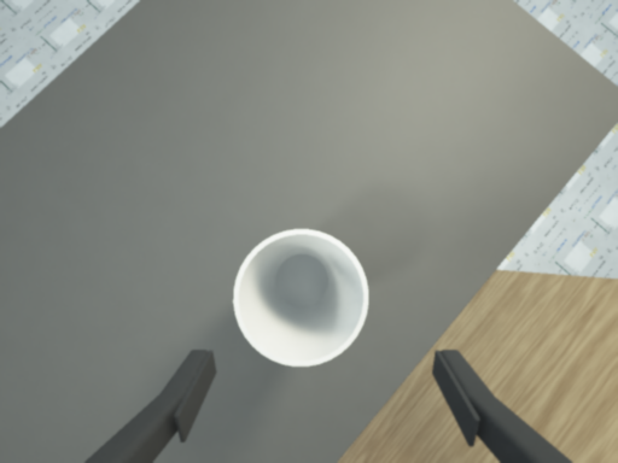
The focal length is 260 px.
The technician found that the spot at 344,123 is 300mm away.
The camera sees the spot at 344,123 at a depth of 300mm.
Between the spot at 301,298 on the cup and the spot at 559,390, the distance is 575mm.
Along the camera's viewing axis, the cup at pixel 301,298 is 278mm out.
